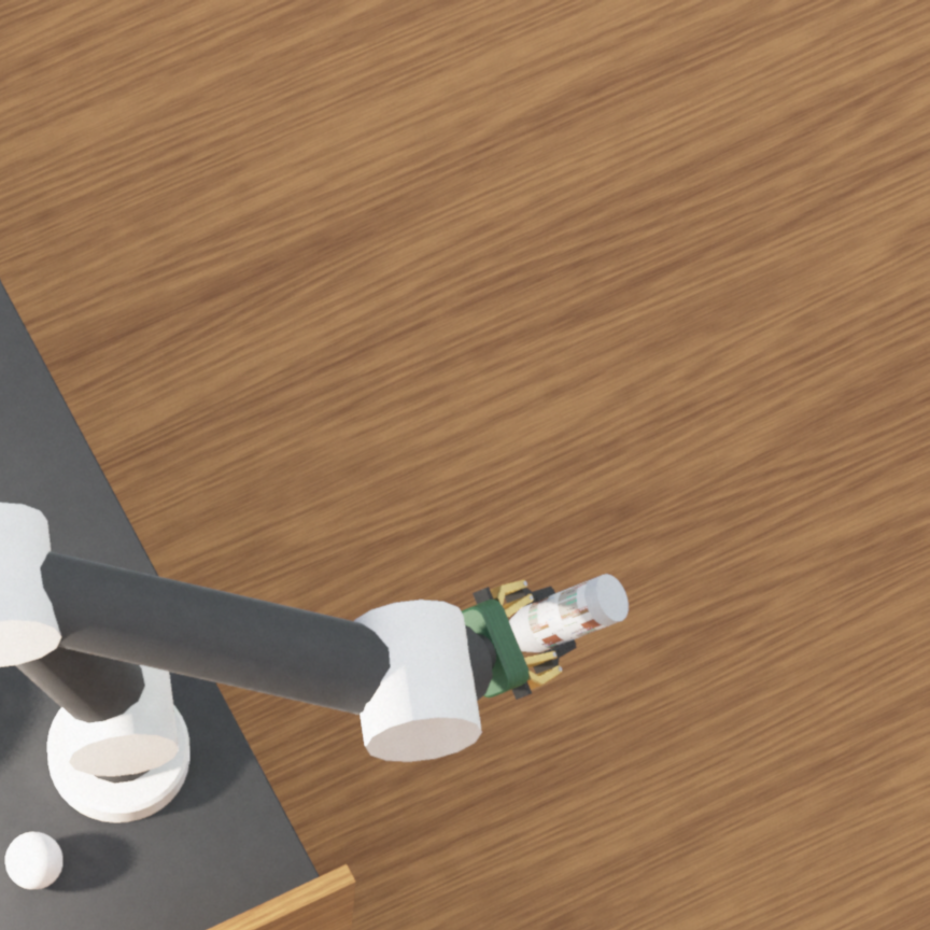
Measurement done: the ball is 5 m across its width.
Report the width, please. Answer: 5 m can't be right. It looks like about 5 cm.
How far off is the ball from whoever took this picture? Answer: roughly 470 cm
